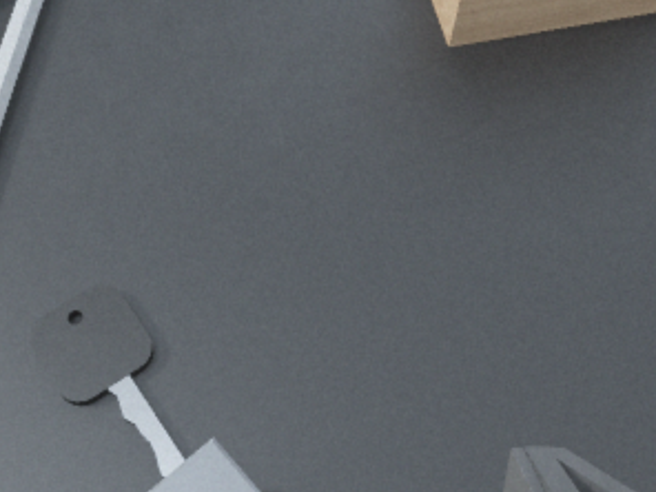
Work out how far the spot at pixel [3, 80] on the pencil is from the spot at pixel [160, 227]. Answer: 7 cm.
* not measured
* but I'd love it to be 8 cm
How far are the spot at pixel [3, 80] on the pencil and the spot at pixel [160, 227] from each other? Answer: 7 cm.
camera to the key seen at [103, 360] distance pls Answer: 23 cm.
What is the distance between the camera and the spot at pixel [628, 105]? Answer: 27 cm.
